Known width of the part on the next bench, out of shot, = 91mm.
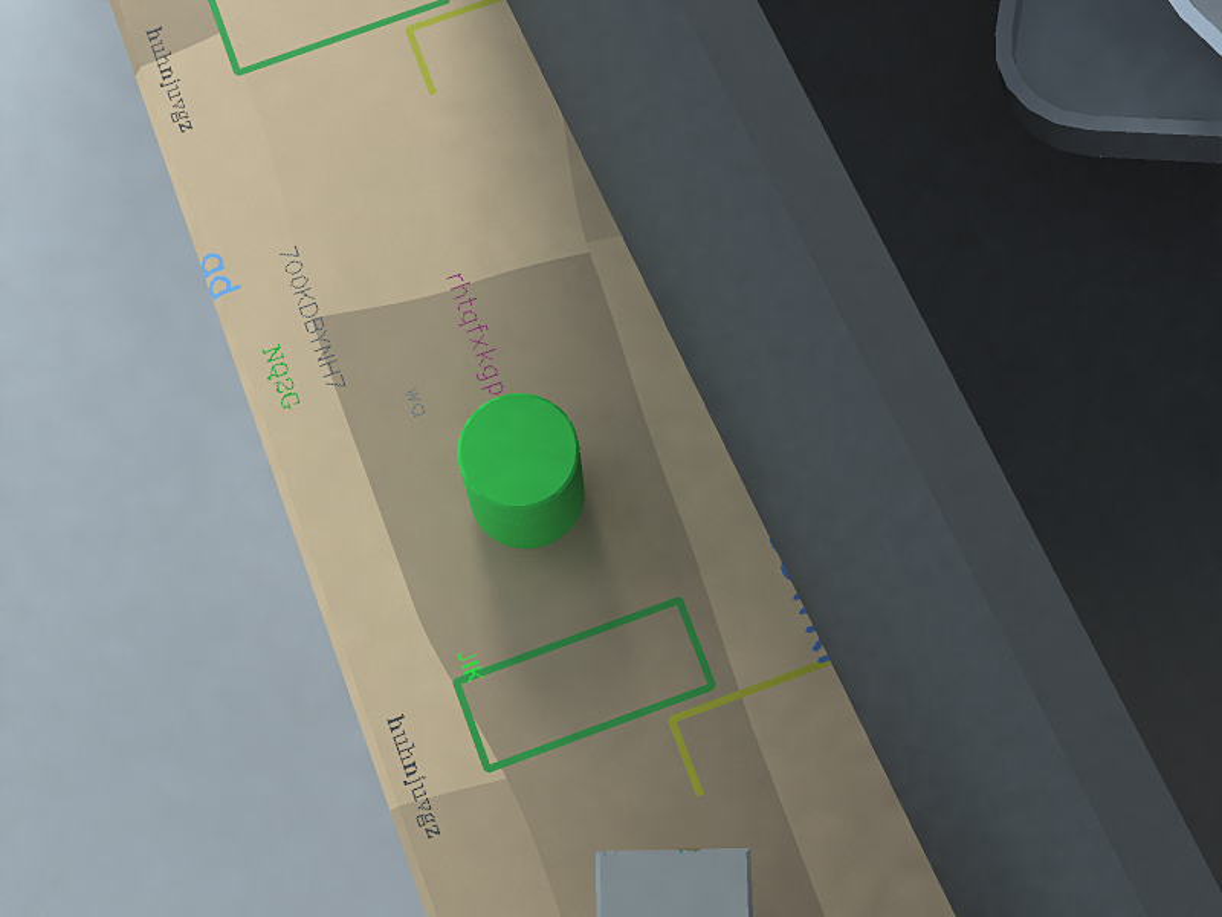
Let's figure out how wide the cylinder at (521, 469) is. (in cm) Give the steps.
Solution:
Distance from the camera ≈ 53.4 cm
Endpoints: (464, 482), (579, 459)
Span in the image = sqrt((579 - 464)^2 + (482 - 459)^2) = 117 px
Focal length ≈ 2690 px
Physical span = distance from the camera * span in the image / focal length = 53.4 * 117 / 2690 = 2.3 cm
